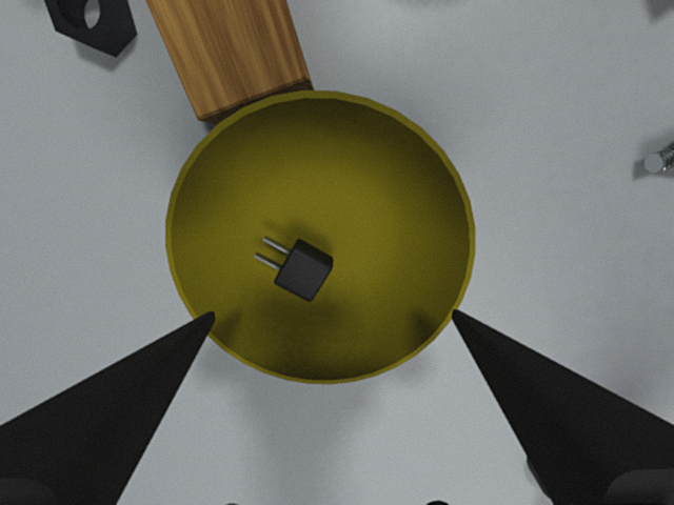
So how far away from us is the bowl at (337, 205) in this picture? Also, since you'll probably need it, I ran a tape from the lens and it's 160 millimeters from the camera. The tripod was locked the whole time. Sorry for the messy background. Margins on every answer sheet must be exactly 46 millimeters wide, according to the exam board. 160 millimeters
